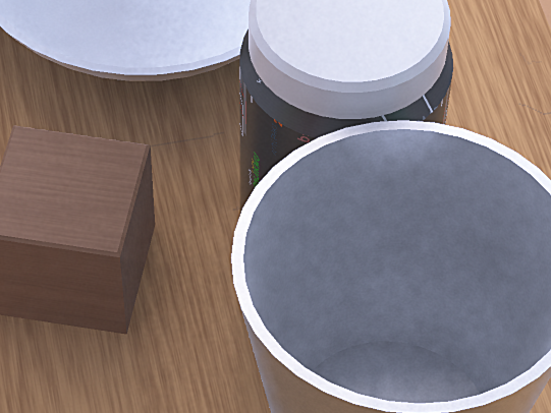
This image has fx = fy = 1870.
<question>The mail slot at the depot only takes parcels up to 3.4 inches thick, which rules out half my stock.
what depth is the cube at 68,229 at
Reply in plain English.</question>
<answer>The cube at 68,229 has a depth from the camera of 21 inches.</answer>
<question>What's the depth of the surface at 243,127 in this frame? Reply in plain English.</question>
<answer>In camera coordinates, the surface at 243,127 has a depth of 21 inches.</answer>
